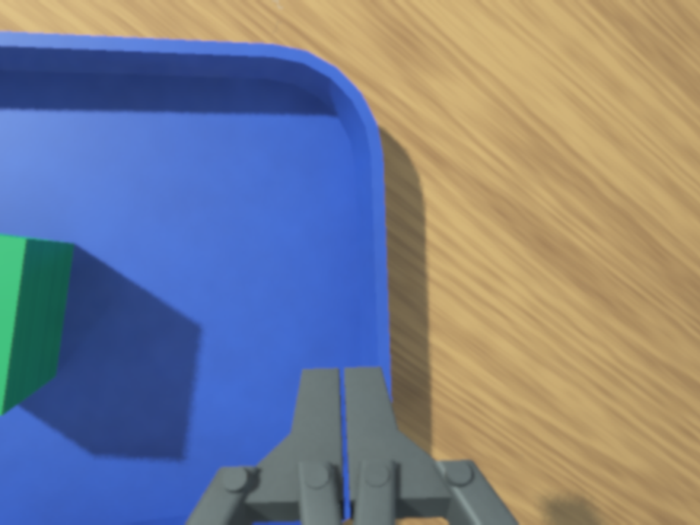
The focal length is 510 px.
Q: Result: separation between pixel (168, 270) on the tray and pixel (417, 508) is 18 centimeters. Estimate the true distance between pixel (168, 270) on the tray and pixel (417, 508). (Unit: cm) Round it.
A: 18 centimeters, as you mentioned.
